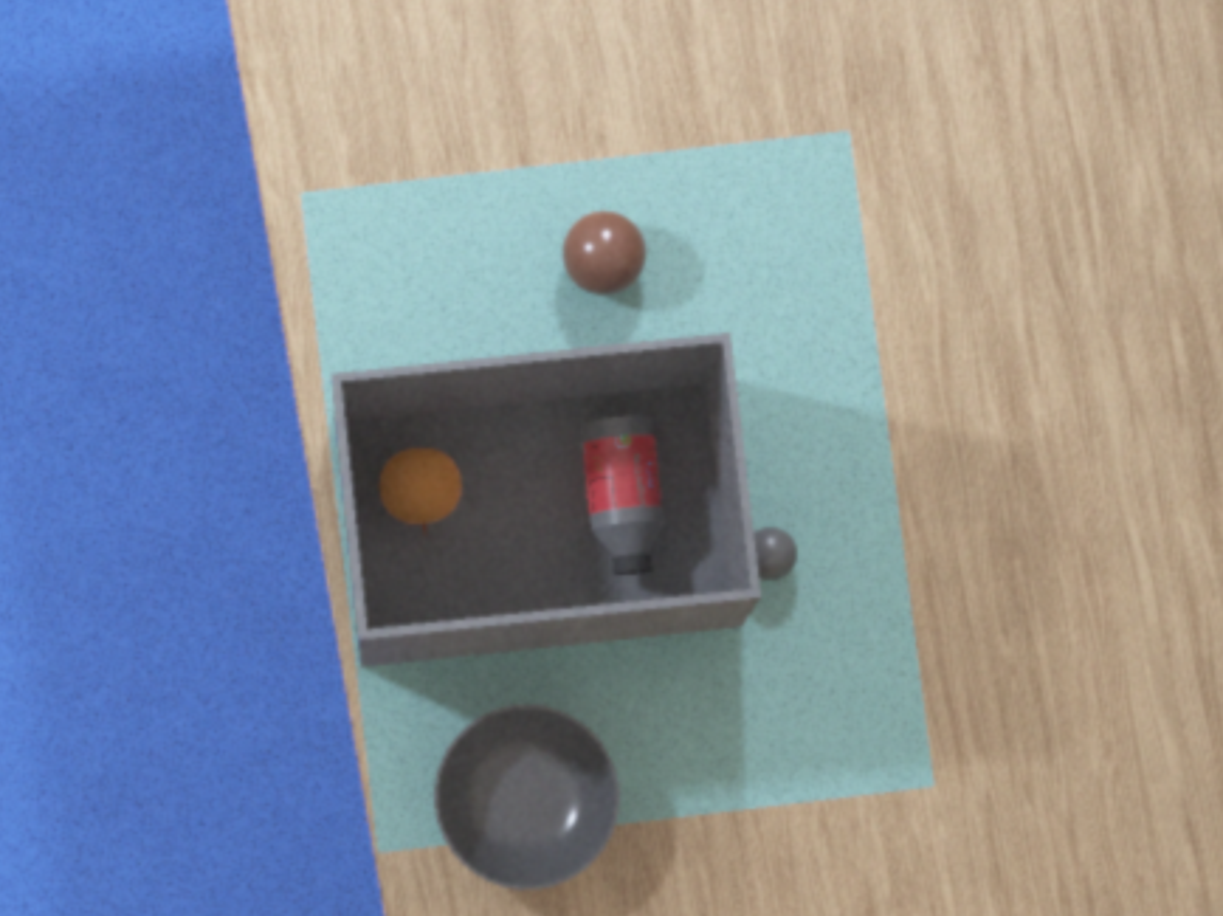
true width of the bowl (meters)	0.14
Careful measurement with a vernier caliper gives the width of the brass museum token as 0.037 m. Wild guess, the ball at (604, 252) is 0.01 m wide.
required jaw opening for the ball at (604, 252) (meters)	0.07
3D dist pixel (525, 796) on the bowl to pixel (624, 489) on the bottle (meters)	0.25
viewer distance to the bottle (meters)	4.24
